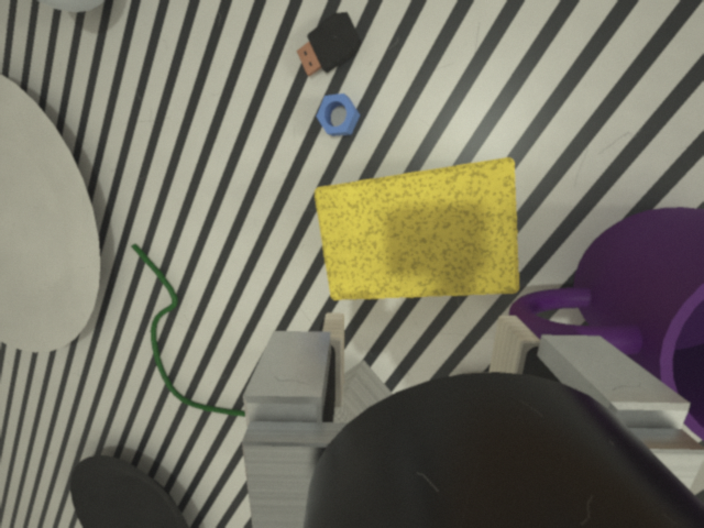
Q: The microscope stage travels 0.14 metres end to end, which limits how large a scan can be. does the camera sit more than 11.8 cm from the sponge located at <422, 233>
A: yes
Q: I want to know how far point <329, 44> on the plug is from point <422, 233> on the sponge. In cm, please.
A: around 11.2 cm
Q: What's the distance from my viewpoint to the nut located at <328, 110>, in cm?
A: around 18.1 cm
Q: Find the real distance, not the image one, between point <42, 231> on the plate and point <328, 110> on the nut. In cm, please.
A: around 27.1 cm
